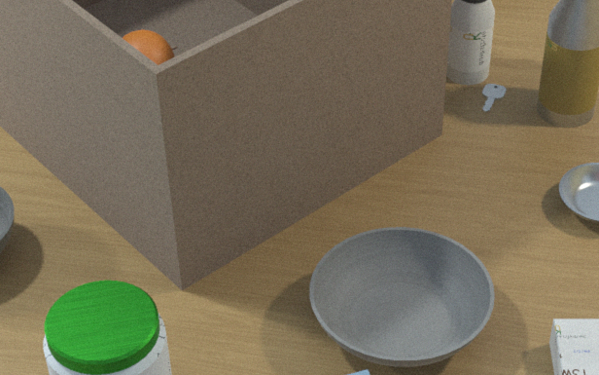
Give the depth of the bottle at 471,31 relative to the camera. Measured from the camera, the bottle at 471,31 is 1223 millimetres away.
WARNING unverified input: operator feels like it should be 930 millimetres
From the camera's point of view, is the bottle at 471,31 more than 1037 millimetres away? Yep.
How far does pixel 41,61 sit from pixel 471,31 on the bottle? Going straight from pixel 471,31 on the bottle to pixel 41,61 covers 402 millimetres.
